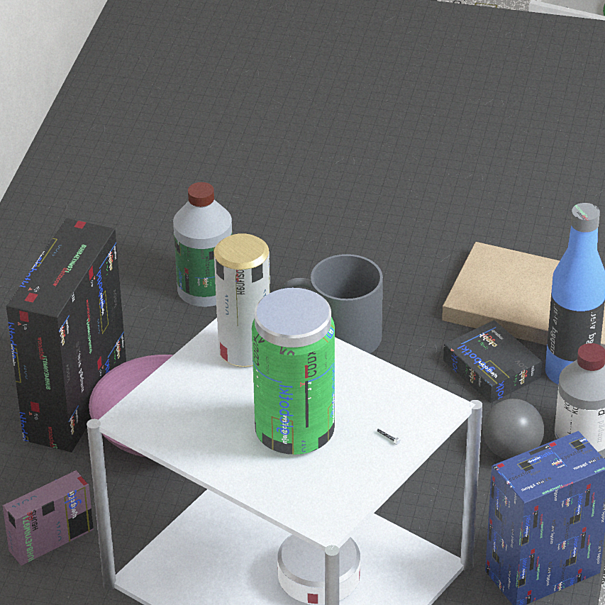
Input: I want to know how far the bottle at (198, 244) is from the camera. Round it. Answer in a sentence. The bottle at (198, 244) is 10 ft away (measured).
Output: It's 10 ft away.
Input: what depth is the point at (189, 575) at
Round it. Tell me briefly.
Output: Depth: 9 ft.
